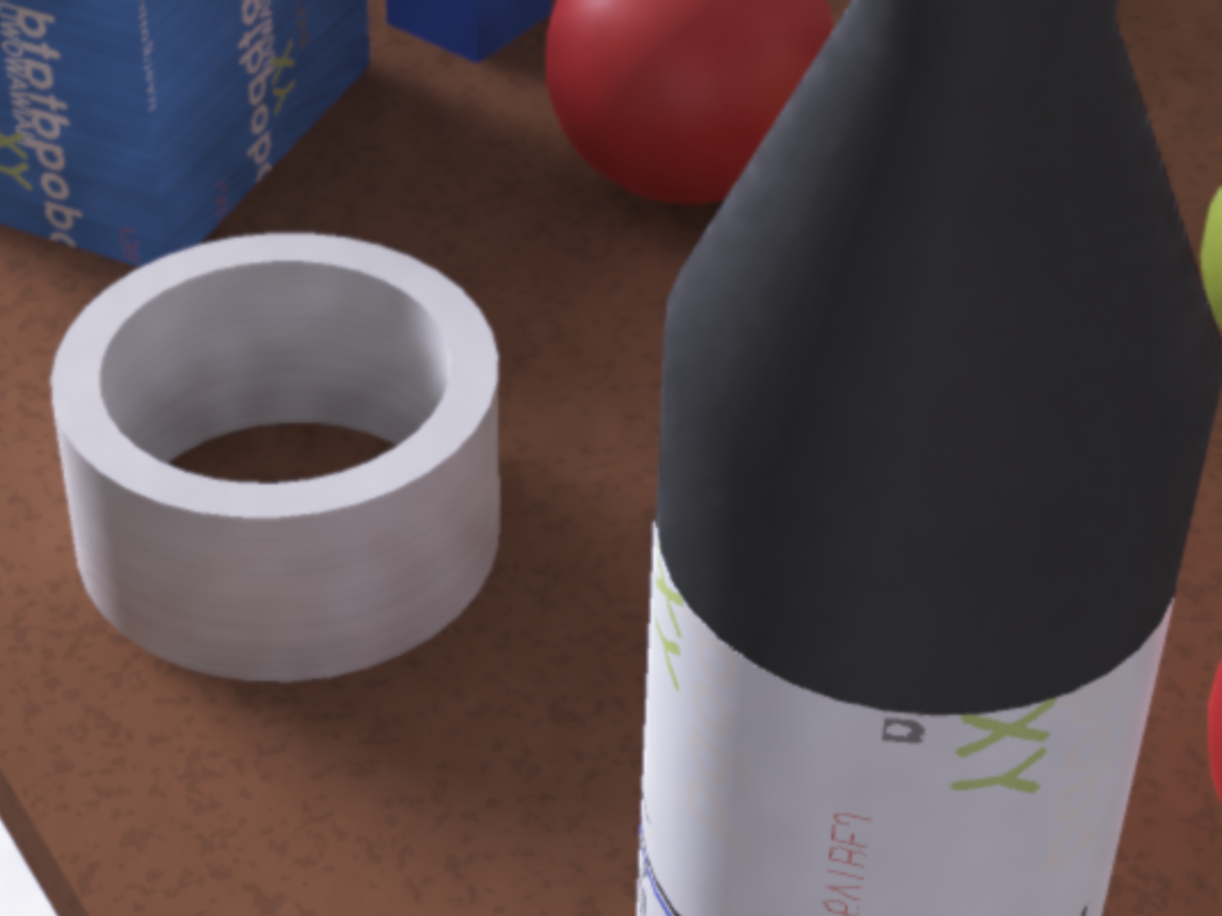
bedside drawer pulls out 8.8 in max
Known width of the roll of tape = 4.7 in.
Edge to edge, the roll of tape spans 4.7 in.
